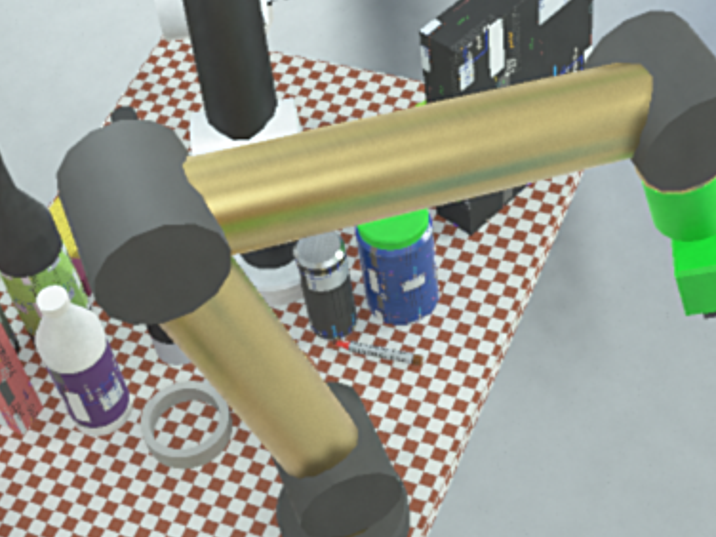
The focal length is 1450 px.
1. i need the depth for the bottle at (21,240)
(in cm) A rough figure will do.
145
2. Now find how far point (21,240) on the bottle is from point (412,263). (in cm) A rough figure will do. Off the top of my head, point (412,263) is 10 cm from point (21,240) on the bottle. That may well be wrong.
40
